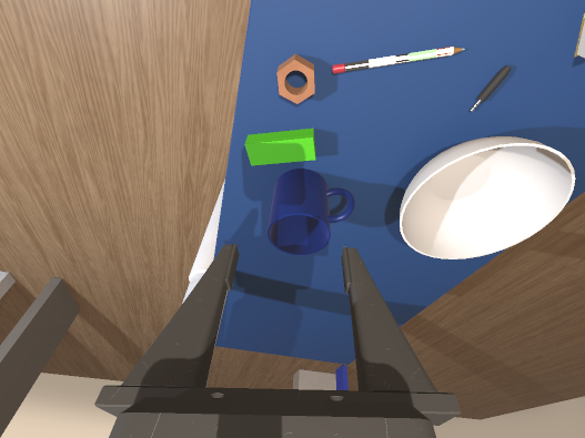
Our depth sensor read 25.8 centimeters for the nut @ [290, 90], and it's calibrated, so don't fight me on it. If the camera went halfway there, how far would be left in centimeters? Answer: 12.9 centimeters
